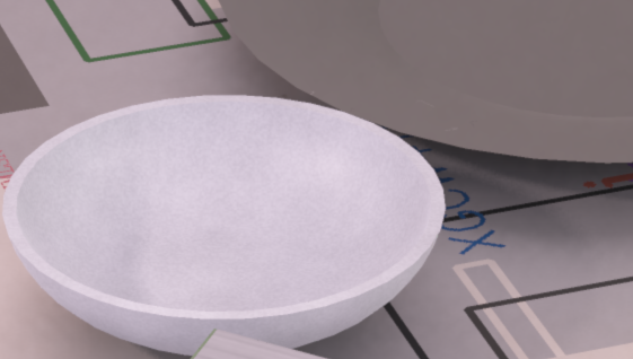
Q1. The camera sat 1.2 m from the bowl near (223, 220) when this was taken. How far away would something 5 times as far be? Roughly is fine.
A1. 6 m.

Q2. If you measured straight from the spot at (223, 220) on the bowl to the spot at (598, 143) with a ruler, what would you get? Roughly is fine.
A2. About 0.12 m.

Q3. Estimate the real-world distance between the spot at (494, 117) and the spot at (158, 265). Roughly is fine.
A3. About 0.12 m.

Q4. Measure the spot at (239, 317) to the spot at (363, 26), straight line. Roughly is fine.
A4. About 0.22 m.

